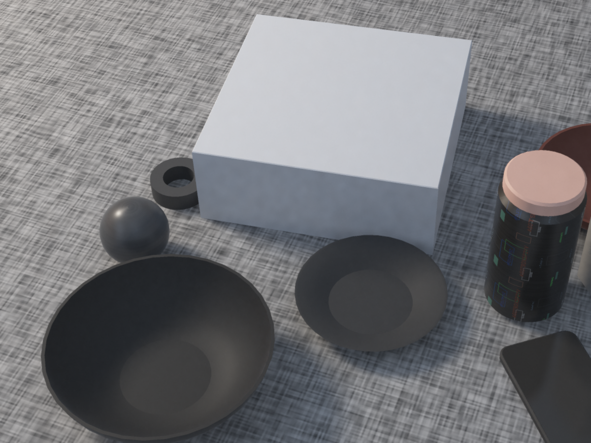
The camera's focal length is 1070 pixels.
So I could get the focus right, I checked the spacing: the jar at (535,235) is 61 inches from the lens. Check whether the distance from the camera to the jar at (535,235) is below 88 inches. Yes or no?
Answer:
Yes
